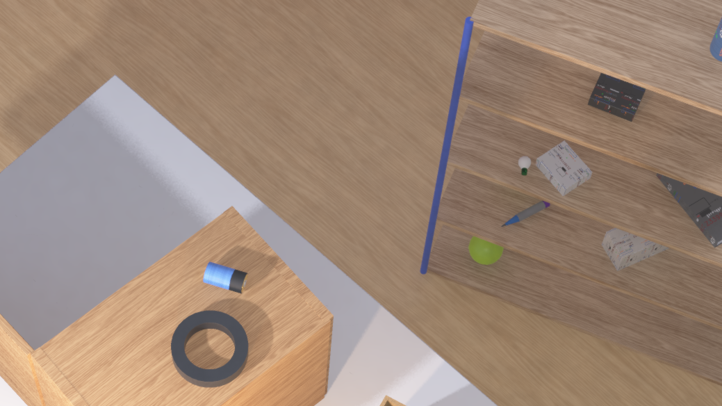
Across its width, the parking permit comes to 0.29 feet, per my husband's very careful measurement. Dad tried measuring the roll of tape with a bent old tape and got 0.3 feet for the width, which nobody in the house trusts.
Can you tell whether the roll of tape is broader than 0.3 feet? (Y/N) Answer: Y.
